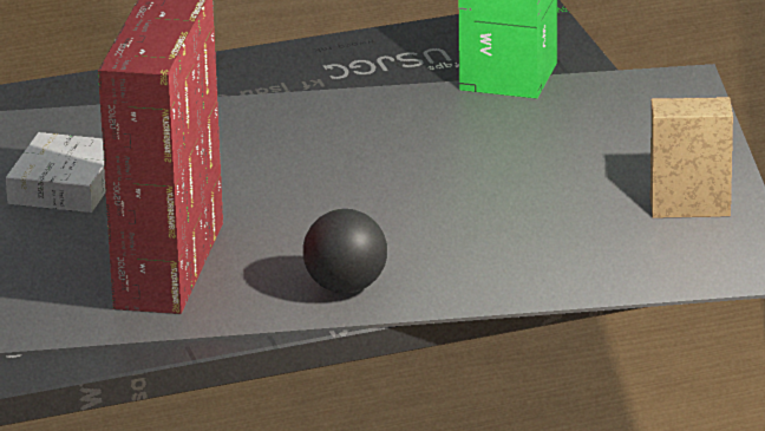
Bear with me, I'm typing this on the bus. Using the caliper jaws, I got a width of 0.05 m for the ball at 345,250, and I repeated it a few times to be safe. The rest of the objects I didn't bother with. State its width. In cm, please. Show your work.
Physical span ≈ 5.0 cm (your figure)
No estimate is needed, so the answer is 5.0 cm.
